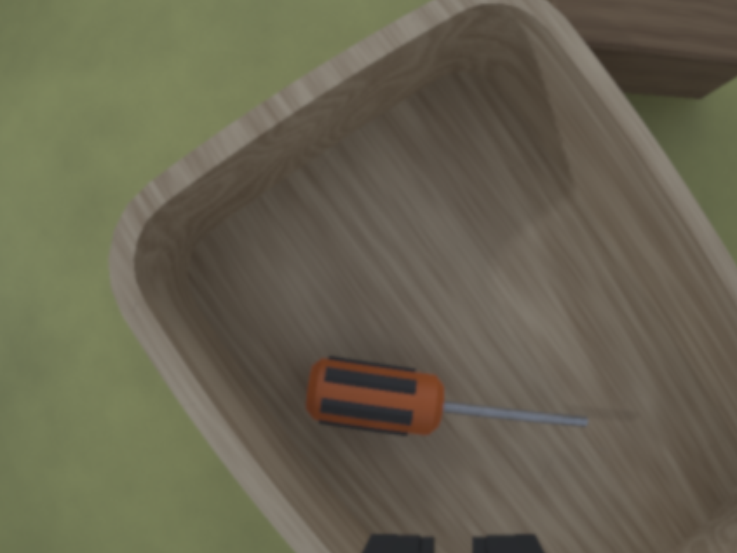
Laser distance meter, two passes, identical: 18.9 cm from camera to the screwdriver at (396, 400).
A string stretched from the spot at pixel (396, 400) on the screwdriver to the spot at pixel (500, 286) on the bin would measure 5.9 cm.
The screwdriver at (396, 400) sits 18.9 cm from the camera.
